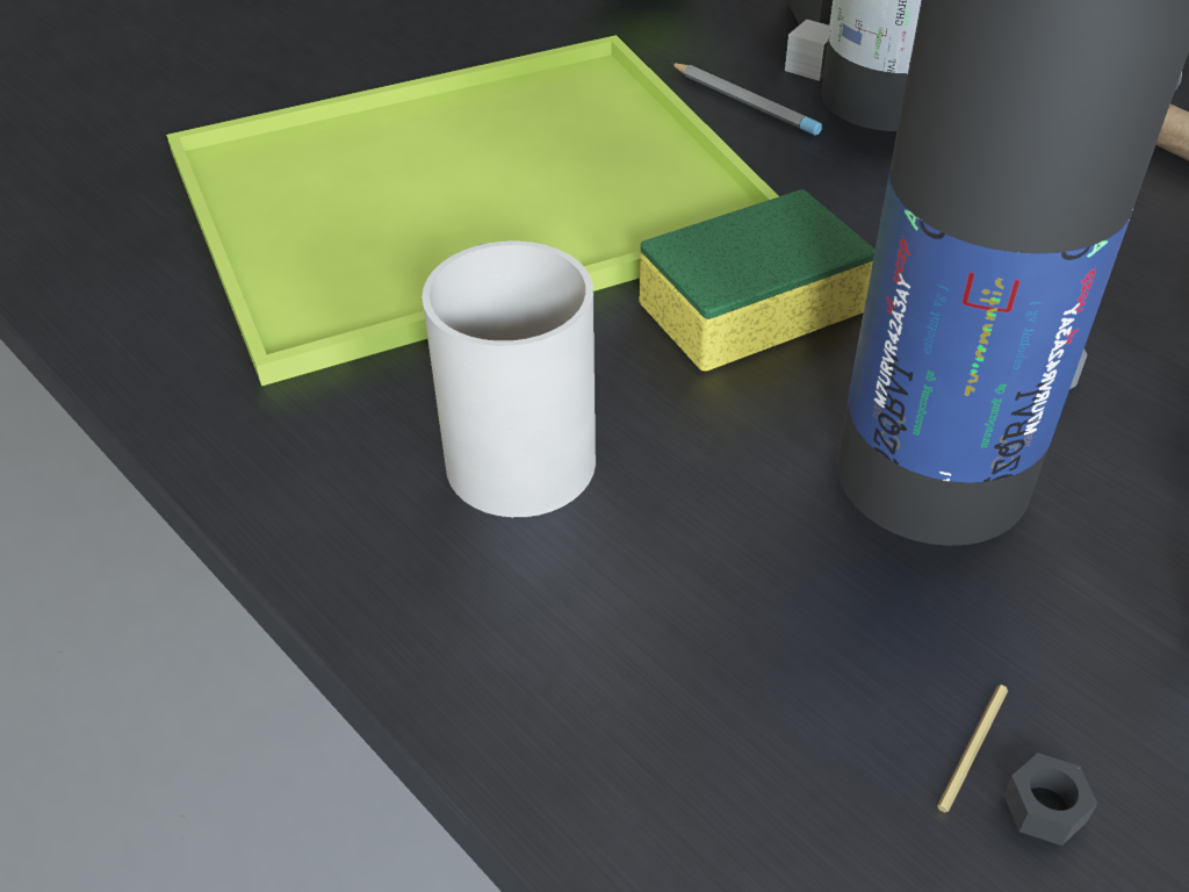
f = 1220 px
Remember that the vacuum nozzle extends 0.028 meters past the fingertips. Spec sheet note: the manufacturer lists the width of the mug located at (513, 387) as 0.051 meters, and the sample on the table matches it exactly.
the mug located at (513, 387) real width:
0.051 meters
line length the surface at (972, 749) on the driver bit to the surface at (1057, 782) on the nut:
0.024 meters
